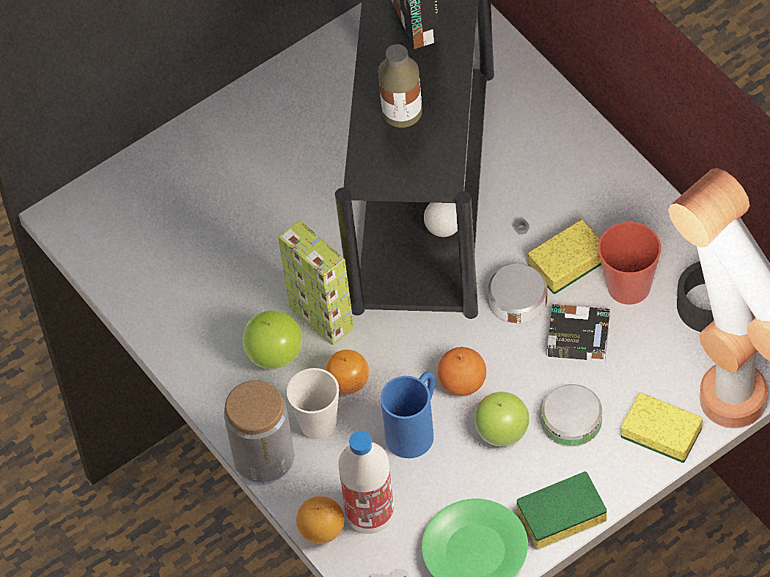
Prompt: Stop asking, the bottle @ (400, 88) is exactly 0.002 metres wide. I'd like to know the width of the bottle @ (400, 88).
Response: That 0.002 metres doesn't fit this picture. I'd estimate 0.05 metres.

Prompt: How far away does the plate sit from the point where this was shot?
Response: approx. 4.04 metres

